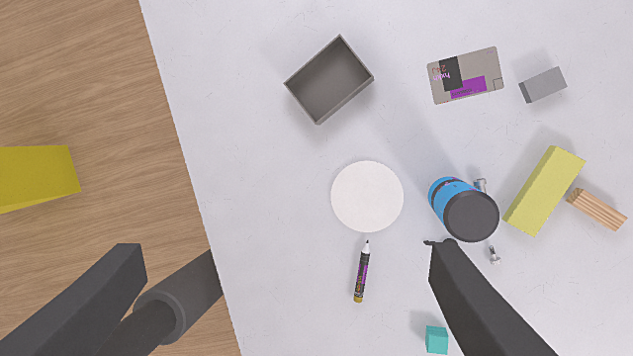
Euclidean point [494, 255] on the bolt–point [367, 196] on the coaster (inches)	7.1
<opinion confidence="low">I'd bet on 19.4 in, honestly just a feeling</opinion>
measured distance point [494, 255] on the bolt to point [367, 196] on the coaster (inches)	7.1
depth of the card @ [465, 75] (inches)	18.8
